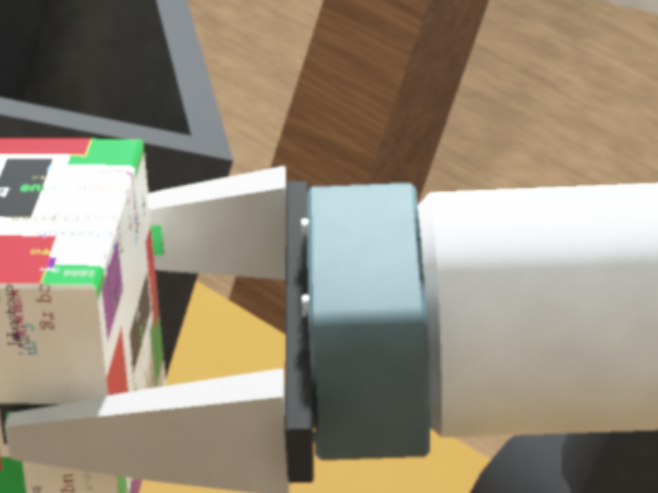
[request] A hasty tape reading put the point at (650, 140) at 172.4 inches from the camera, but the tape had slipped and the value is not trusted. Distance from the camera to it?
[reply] Approximately 148.5 inches
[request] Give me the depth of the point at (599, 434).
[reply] Approximately 31.8 inches
